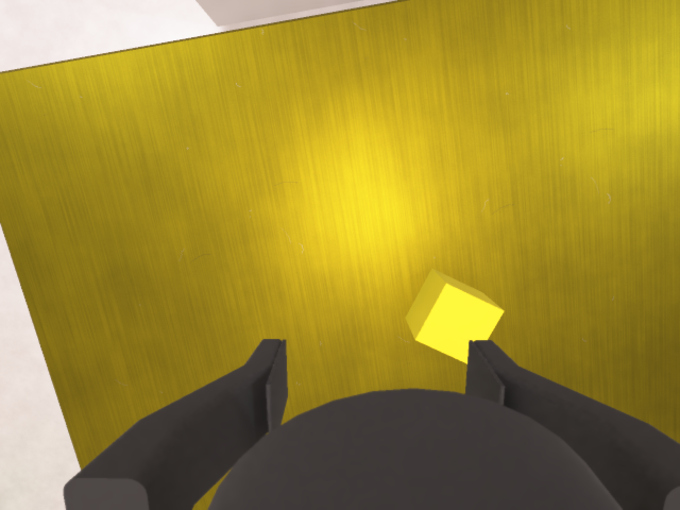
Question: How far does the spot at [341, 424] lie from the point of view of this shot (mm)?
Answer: The distance from the camera to the spot at [341, 424] is 57 mm.

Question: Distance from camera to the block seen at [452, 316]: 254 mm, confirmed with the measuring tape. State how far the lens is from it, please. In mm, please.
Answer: Along the camera's viewing axis, the block seen at [452, 316] is 254 mm out.

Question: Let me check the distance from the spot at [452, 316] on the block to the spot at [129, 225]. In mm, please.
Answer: The distance from the spot at [452, 316] on the block to the spot at [129, 225] is 223 mm.

